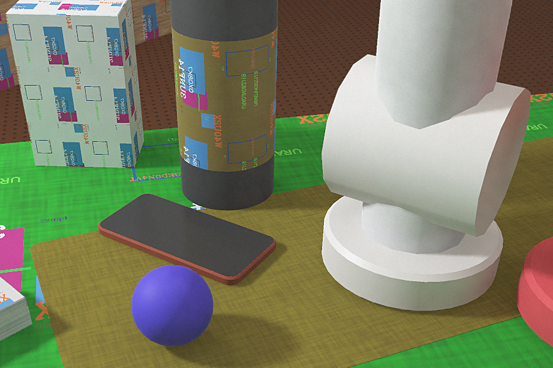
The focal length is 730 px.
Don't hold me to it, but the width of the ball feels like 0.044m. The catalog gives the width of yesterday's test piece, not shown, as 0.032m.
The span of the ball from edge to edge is 0.054m.
